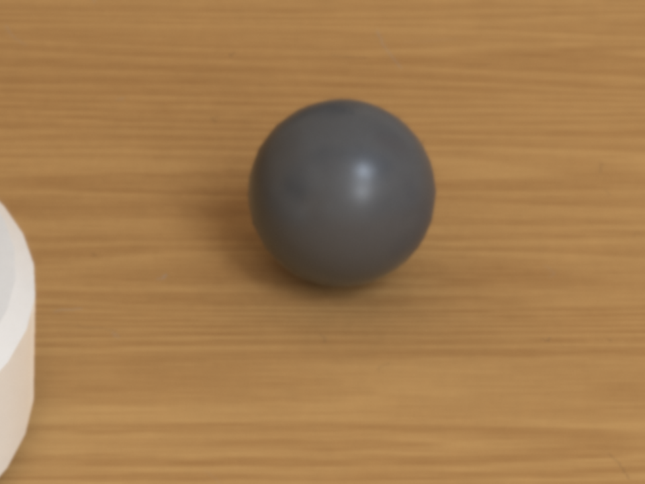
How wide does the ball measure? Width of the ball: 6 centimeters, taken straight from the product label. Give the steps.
Physical size = 6.0 cm, as given
Answer: 6.0 cm
